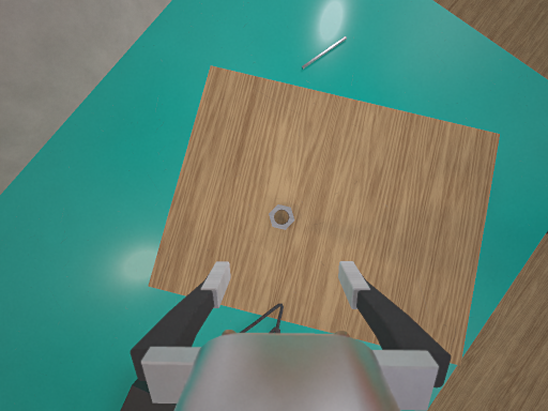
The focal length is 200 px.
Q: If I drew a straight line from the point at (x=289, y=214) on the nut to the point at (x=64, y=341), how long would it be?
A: 291 mm.
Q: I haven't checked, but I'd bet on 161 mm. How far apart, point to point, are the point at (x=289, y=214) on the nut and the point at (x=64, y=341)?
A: 291 mm.
